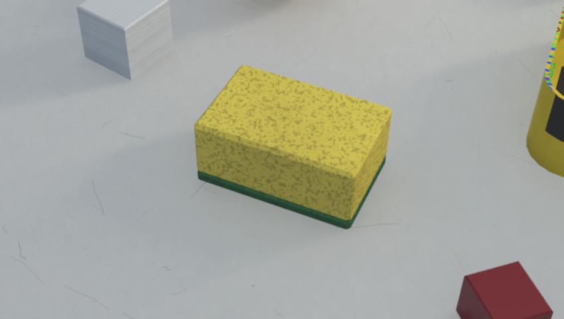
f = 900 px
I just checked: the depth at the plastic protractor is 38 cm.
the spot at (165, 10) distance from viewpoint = 54.3 cm
